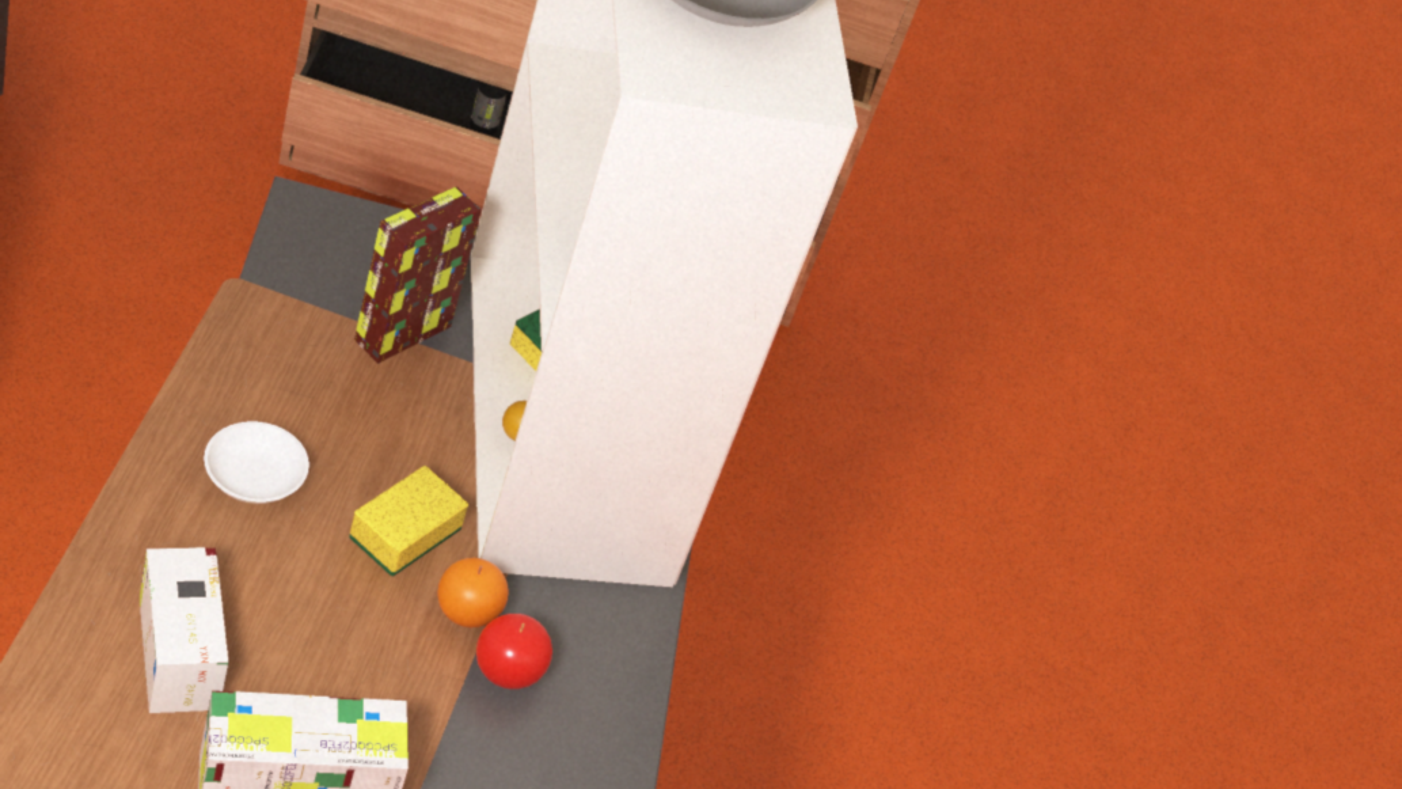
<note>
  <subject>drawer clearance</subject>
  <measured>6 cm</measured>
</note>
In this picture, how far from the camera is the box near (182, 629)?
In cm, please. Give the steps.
Physical size ≈ 14.1 cm
Opposite edges: (176, 549), (190, 710)
Size in pixels = √((190 - 176)² + (710 - 549)²) = 162 px
Focal length ≈ 2500 px
Distance = focal length · physical size / size in pixels = 2500 · 14.1 / 162 = 217.6 cm
